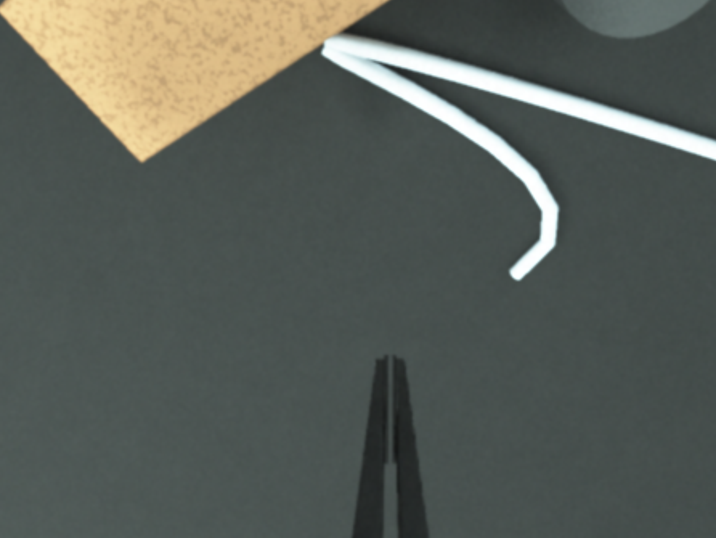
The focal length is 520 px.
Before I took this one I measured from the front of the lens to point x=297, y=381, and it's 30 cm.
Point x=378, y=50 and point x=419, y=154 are 4.5 cm apart.
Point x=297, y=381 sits 30 cm from the camera.
